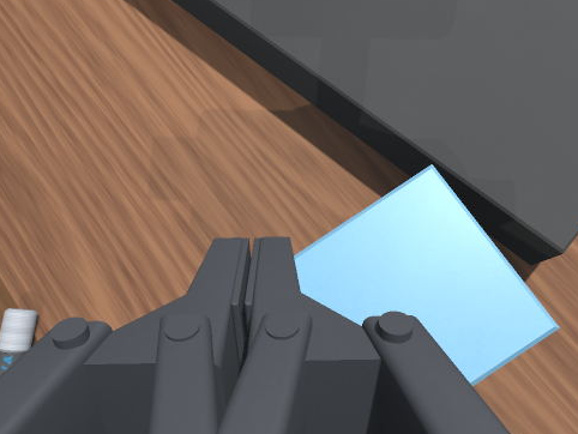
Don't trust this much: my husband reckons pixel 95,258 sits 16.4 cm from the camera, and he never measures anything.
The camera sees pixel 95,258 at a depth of 18.2 cm.
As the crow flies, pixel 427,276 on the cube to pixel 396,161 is 6.1 cm.
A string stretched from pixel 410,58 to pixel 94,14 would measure 14 cm.
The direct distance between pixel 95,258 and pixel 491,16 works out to 16 cm.
